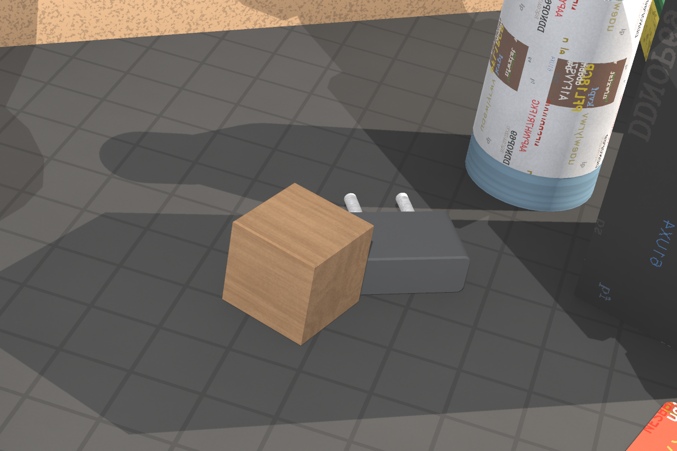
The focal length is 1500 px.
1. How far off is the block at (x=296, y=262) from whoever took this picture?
~452 millimeters
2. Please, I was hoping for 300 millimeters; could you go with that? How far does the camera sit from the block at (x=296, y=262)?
~452 millimeters
